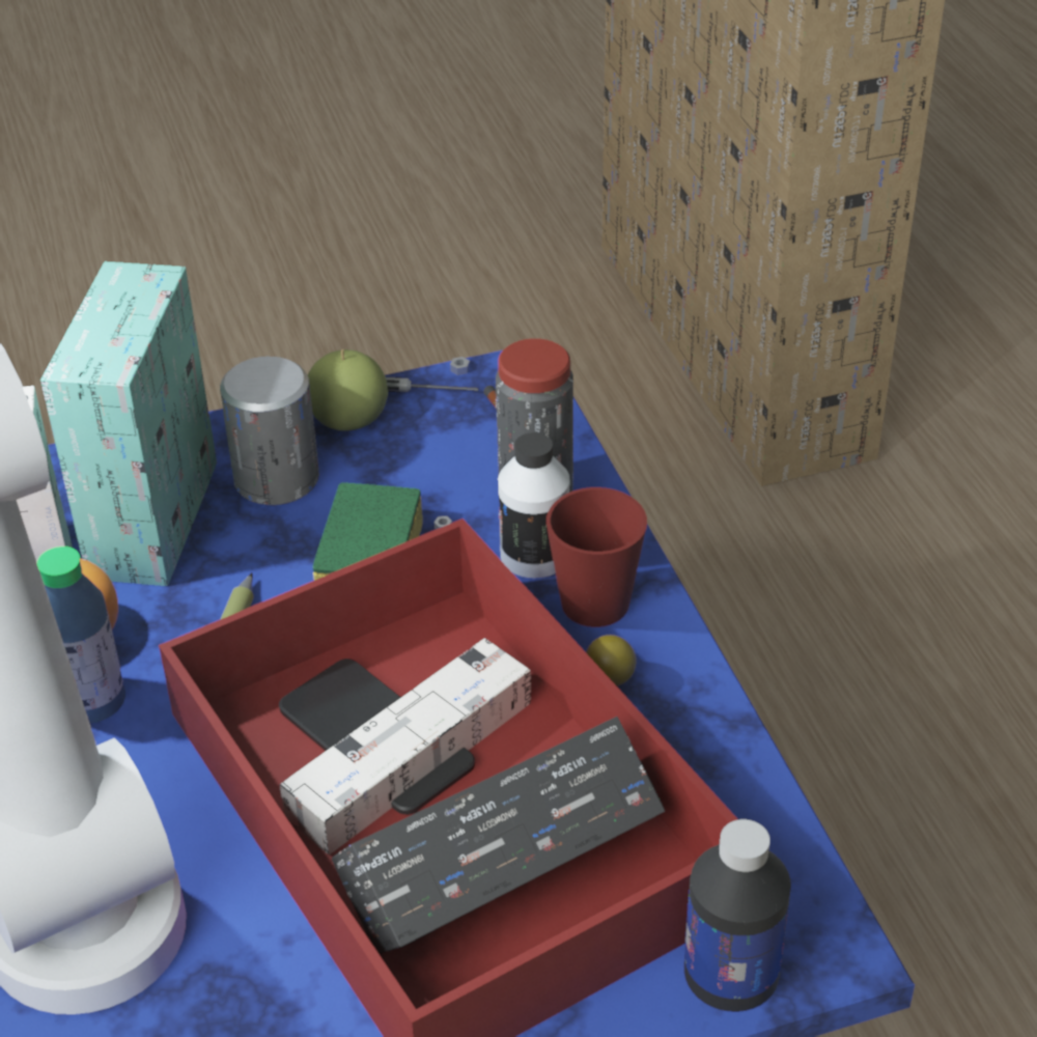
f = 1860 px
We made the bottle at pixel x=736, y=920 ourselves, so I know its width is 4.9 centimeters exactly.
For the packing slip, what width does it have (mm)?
49 mm.

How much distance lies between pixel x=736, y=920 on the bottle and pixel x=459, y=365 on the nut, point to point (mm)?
581 mm.

